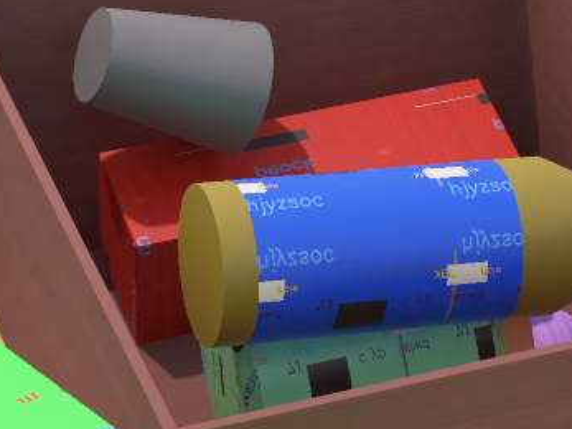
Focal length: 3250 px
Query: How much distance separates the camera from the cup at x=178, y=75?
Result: 1.54m.
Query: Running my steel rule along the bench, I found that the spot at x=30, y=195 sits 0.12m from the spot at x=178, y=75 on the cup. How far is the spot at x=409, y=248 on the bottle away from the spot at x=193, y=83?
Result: 0.21m.
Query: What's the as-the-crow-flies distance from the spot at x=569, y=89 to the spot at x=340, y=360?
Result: 0.26m.
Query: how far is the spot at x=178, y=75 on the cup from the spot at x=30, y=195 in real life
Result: 0.12m.
